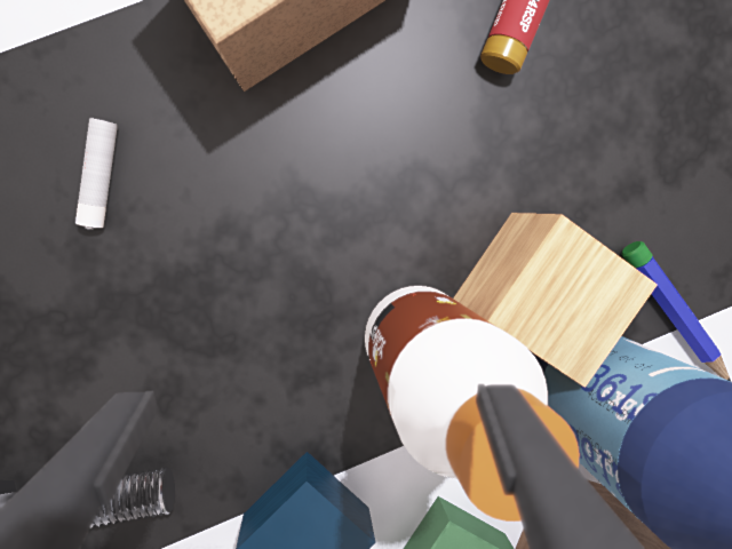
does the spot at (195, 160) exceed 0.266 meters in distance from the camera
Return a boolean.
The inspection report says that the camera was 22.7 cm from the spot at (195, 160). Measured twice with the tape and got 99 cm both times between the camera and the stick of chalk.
False.

